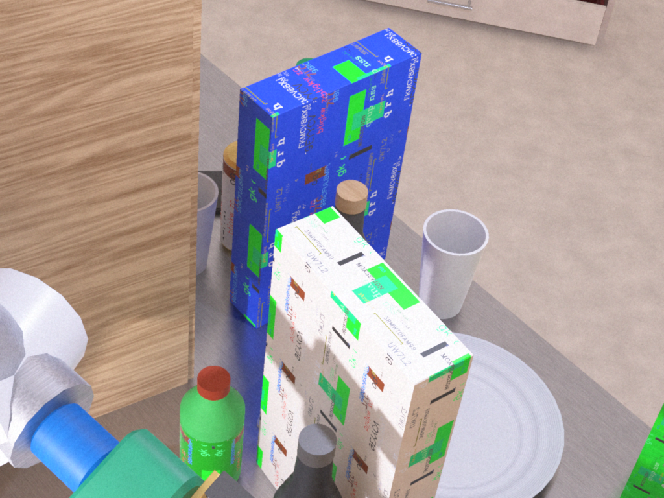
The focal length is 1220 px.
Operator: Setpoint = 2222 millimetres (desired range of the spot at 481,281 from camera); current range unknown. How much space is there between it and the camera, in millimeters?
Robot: 2454 millimetres
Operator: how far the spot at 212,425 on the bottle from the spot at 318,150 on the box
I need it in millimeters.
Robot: 289 millimetres
